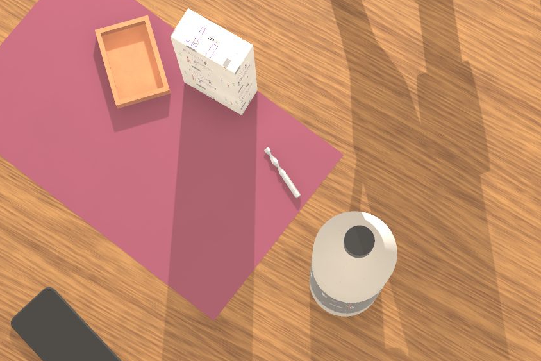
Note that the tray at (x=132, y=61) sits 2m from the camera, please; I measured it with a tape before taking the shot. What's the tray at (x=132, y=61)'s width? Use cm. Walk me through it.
Distance from the camera: about 200.0 cm (given)
Edge pixels: (105, 69), (159, 54)
Size in the image = sqrt((159 - 105)^2 + (69 - 54)^2) = 56 px
Focal length: about 1150 px
Physical size = distance from the camera * size in the image / focal length = 200.0 * 56 / 1150 = 9.7 cm
